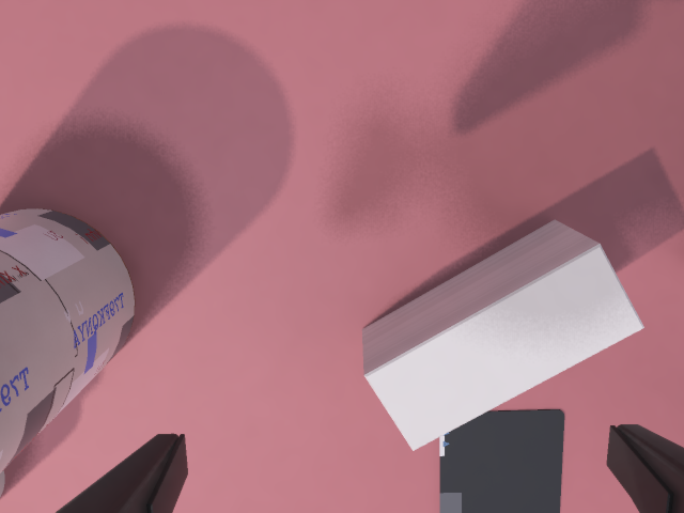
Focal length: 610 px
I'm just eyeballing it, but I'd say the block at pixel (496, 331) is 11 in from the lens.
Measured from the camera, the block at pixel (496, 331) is 8.1 in away.
